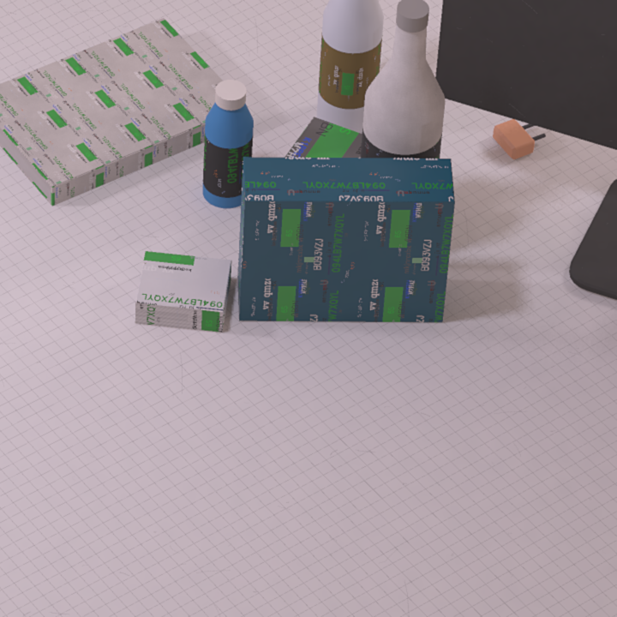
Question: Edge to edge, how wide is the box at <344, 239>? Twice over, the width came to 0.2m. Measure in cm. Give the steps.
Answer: Real size = 20.0 cm (as stated)
There's nothing to calculate: the width is 20.0 cm.
